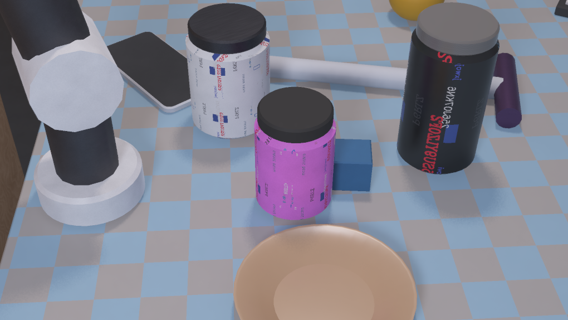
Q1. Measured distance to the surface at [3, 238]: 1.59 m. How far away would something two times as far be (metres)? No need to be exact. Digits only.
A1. 3.18

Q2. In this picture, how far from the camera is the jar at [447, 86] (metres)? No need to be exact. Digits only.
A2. 0.85

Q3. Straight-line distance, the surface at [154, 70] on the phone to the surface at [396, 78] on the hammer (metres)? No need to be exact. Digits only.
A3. 0.35

